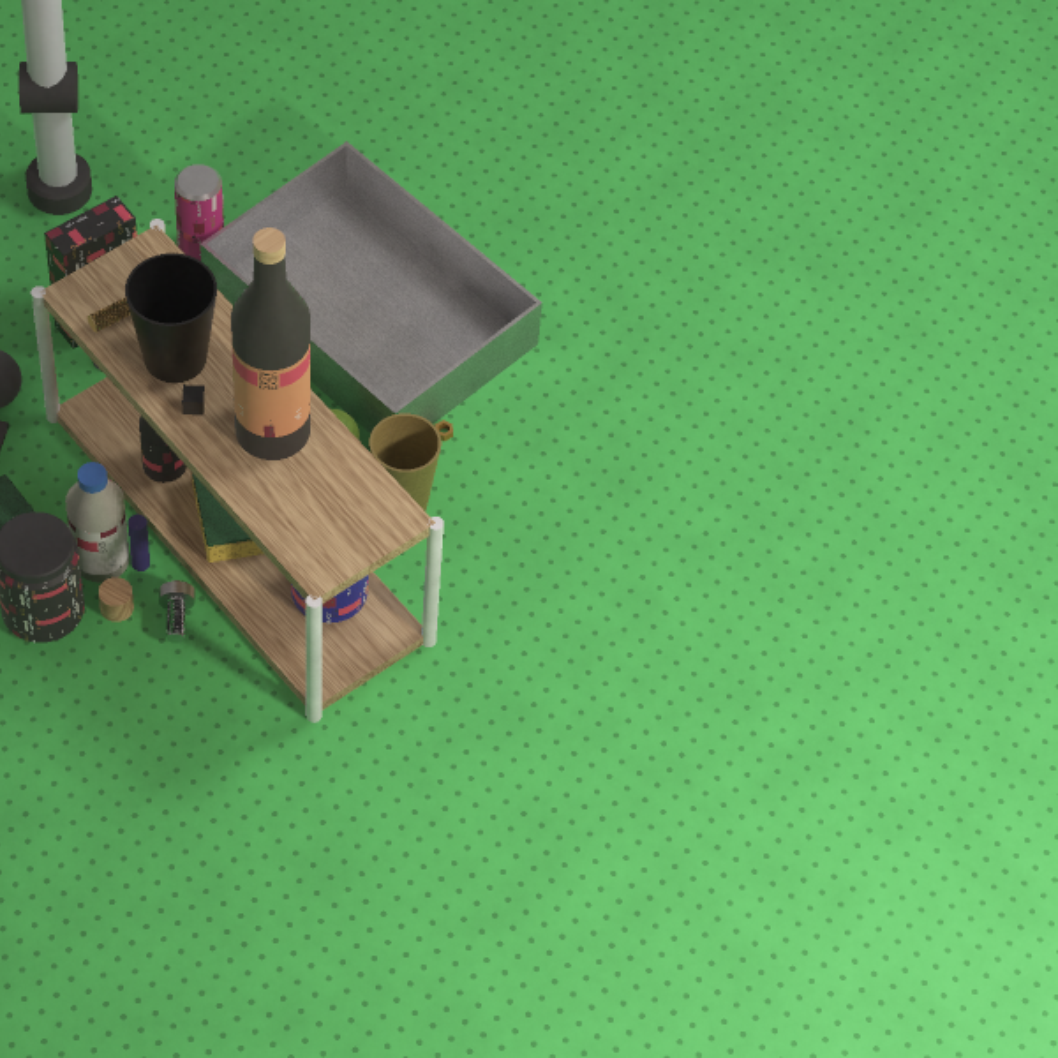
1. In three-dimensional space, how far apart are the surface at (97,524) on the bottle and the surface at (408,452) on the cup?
Approximately 35 centimetres.
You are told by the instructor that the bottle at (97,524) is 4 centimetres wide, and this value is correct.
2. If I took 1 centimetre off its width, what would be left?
Going by the figure you gave, it's 3 centimetres.
